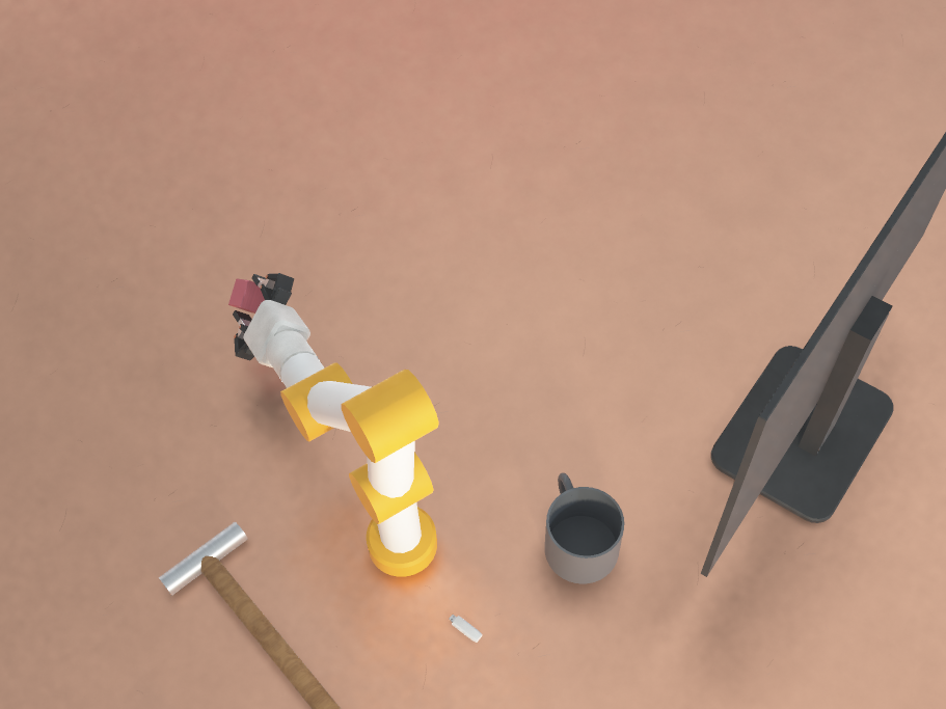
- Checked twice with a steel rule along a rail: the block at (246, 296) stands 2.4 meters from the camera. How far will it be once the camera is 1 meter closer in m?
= 1.4
